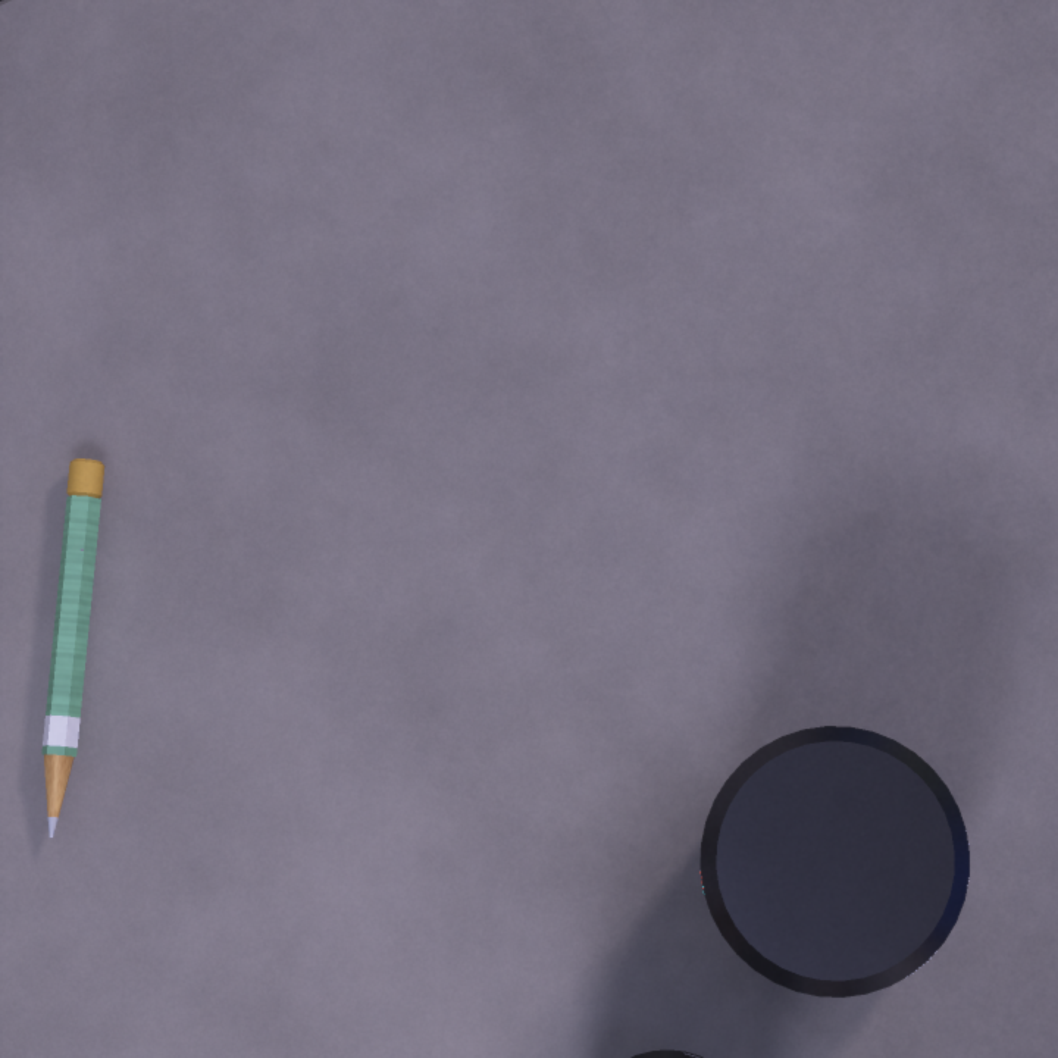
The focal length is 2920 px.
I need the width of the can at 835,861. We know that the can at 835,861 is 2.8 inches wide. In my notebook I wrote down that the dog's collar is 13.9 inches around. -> 2.8 inches
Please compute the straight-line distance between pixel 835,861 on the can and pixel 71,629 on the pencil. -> 10.8 inches
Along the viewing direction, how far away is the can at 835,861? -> 30.3 inches
